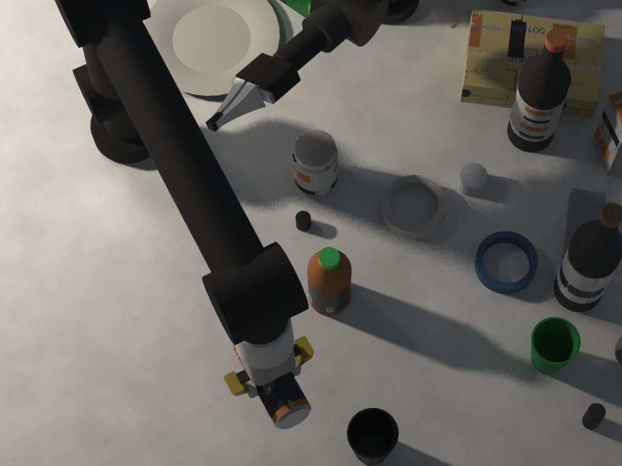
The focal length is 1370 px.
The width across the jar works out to 0.07 m.
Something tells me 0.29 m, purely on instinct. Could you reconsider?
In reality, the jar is 0.07 m wide.
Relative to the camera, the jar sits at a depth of 2.08 m.
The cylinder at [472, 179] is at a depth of 2.17 m.
